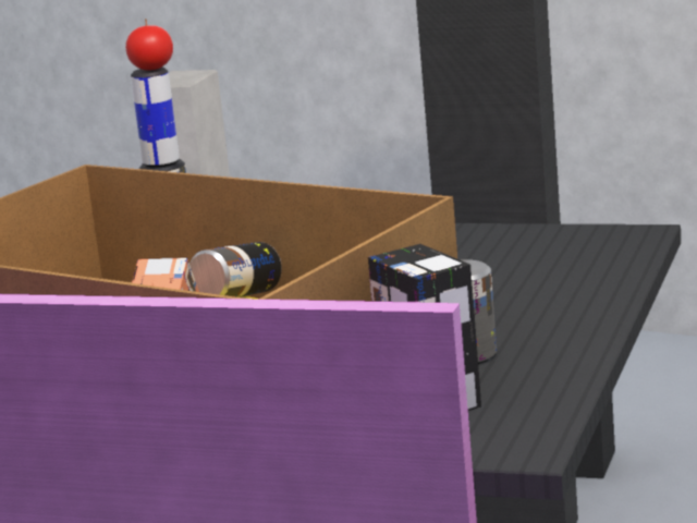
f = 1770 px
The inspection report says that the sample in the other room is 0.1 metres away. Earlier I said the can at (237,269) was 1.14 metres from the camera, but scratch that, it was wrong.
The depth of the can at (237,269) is 2.22 metres.
